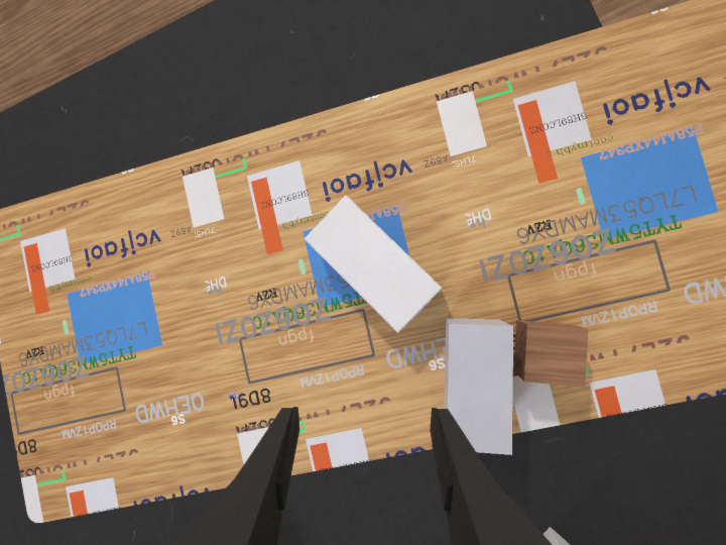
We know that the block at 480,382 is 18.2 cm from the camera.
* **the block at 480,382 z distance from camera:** 18.2 cm.
